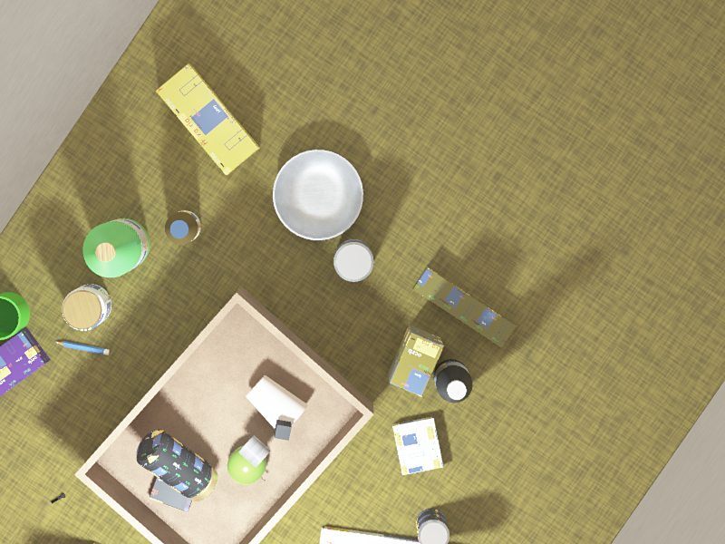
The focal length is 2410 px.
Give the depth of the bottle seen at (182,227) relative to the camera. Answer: Approx. 3.95 meters.
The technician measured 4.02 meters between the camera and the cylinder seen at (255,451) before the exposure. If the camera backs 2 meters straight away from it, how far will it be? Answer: 6.02 meters.
